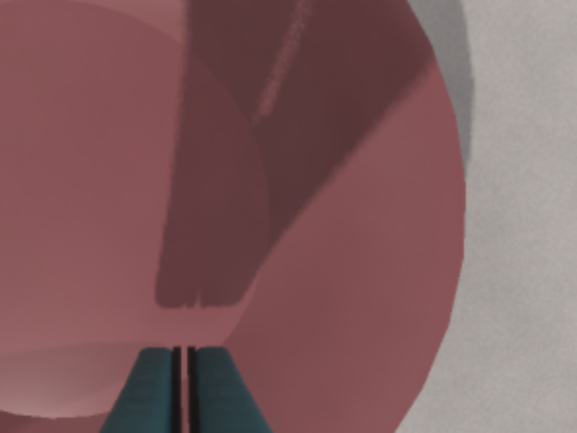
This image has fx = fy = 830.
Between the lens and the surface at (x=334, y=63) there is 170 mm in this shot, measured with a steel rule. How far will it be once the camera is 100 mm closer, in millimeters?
70 mm.

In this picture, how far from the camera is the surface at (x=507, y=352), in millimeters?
Approx. 211 mm.

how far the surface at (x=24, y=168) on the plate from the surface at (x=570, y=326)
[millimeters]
Approx. 134 mm.

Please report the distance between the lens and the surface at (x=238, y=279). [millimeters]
Approx. 191 mm.

